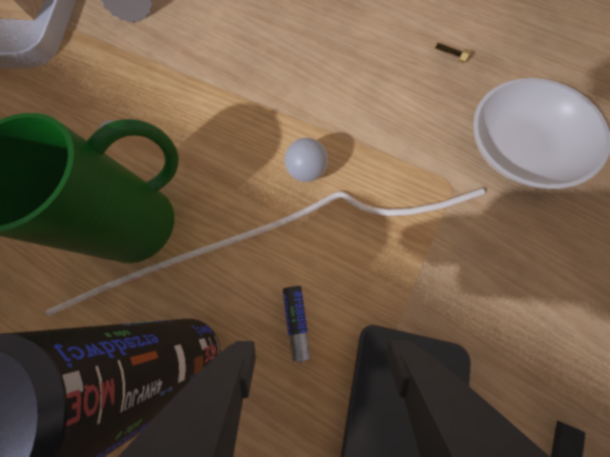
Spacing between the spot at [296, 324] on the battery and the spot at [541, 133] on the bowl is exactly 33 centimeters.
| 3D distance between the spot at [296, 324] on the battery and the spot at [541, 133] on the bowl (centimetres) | 33 |
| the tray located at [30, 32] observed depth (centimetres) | 40 |
